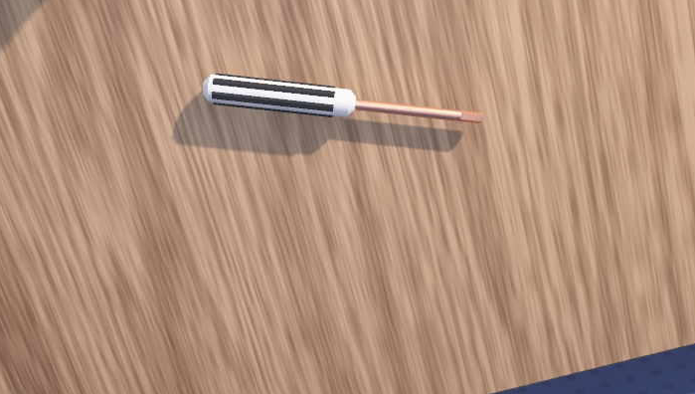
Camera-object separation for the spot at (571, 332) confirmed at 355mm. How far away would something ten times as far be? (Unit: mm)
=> 3550mm
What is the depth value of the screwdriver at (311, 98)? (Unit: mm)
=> 310mm
